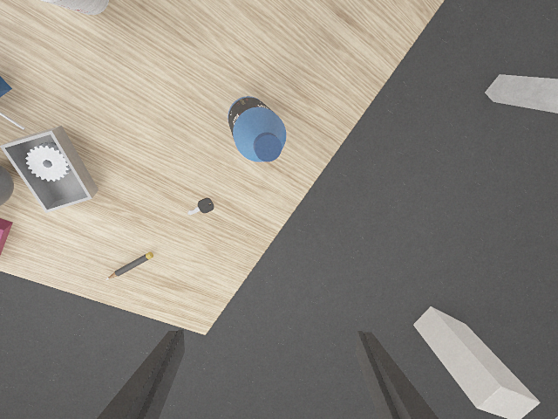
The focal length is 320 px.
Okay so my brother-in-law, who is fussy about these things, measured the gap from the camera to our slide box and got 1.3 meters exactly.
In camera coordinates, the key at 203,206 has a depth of 0.562 meters.
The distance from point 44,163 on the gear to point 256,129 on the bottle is 0.328 meters.
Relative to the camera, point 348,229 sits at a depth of 1.695 meters.
